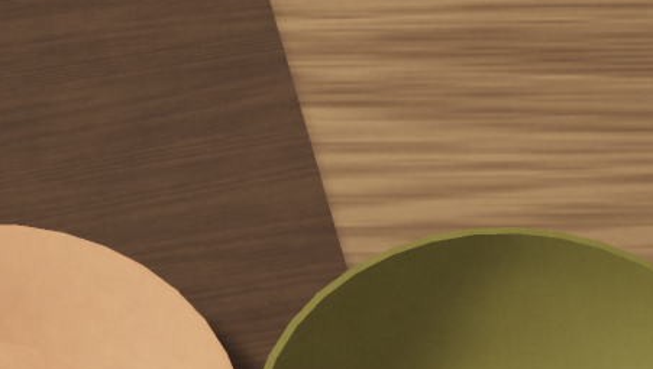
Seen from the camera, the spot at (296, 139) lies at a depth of 112 cm.
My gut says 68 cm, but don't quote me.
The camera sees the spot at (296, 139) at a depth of 112 cm.
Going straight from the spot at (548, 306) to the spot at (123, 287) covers 16 cm.
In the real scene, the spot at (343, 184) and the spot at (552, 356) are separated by 12 cm, point to point.
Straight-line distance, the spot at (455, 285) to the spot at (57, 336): 15 cm.
